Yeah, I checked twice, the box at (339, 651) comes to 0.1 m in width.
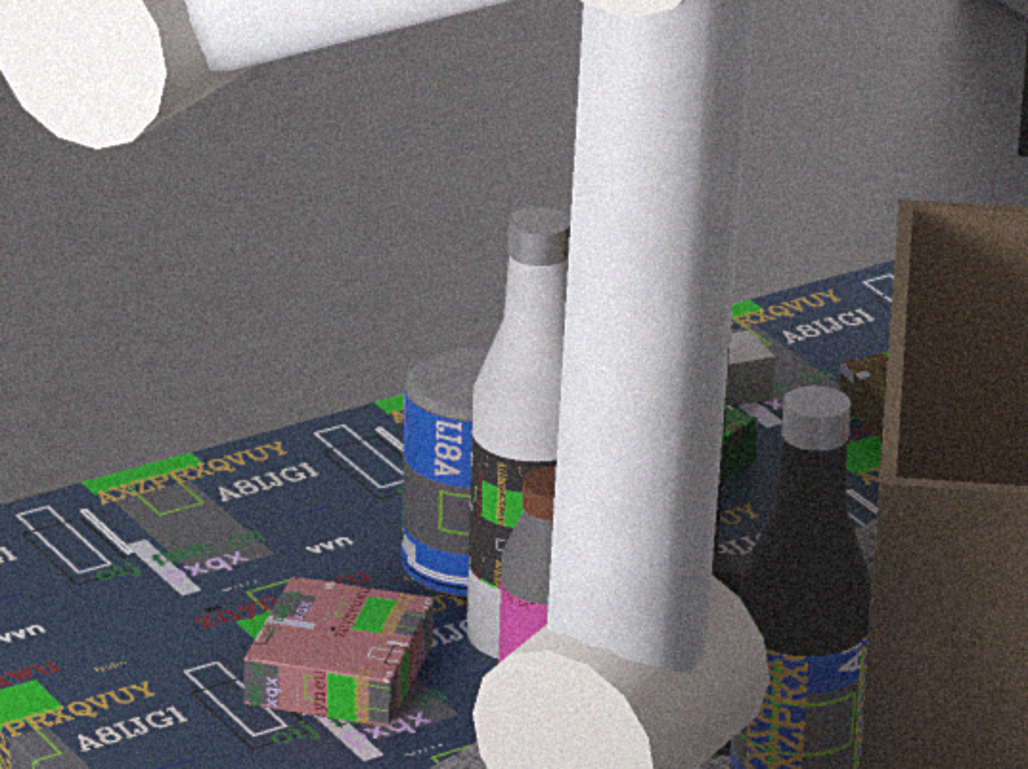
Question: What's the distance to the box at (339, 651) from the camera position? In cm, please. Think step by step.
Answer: Actual span ≈ 10.0 cm, as given
Edge pixels: (257, 638), (419, 664)
Span in pixels = √((419 - 257)² + (664 - 638)²) = 164 px
Focal length ≈ 5220 px
Depth = focal length × actual span / span in pixels = 5220 × 10.0 / 164 = 318.3 cm
